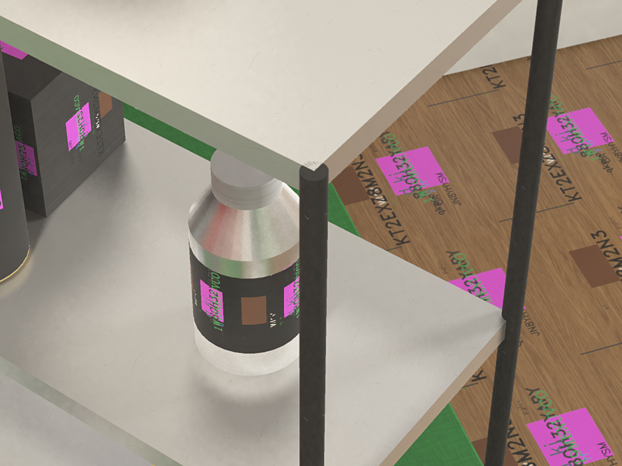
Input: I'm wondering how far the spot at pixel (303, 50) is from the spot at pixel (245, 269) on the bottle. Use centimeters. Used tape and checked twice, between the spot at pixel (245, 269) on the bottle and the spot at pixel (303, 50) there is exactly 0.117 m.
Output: 11.7
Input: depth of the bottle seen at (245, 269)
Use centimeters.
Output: 61.9
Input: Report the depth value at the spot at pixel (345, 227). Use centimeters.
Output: 96.7
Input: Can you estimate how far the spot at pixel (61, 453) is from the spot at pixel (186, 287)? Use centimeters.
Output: 19
